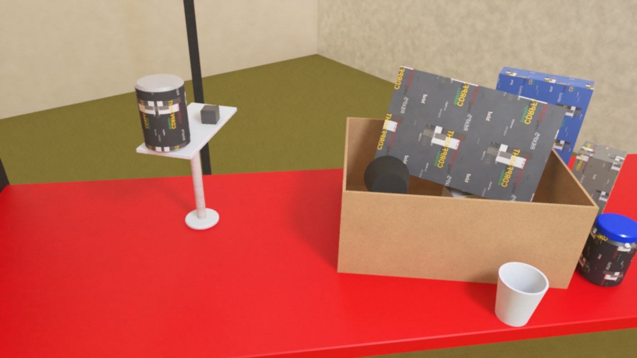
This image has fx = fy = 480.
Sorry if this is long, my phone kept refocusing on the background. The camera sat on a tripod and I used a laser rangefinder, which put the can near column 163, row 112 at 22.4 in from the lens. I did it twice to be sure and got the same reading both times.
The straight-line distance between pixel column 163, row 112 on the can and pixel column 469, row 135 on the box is 16.8 in.
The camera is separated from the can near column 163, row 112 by 22.4 in.
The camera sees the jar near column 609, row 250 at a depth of 24.3 in.
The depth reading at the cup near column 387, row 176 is 25.8 in.
